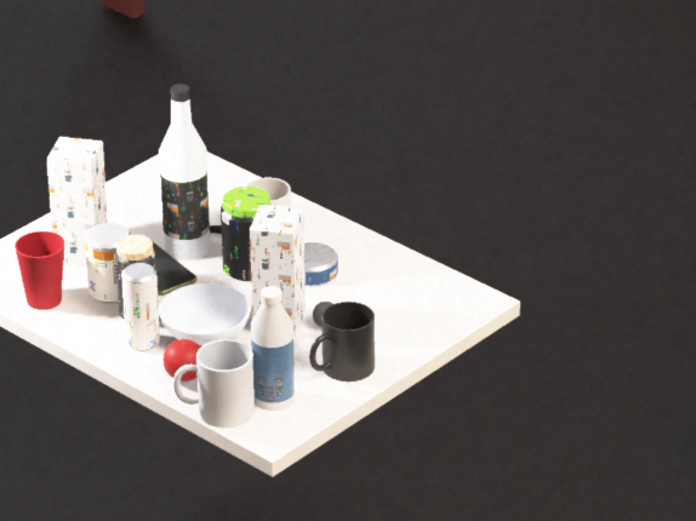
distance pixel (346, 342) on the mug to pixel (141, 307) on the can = 0.33 m
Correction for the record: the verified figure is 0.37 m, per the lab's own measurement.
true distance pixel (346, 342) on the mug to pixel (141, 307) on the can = 0.37 m
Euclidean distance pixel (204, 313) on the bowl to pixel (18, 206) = 1.93 m
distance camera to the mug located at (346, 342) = 5.19 m
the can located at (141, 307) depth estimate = 5.26 m
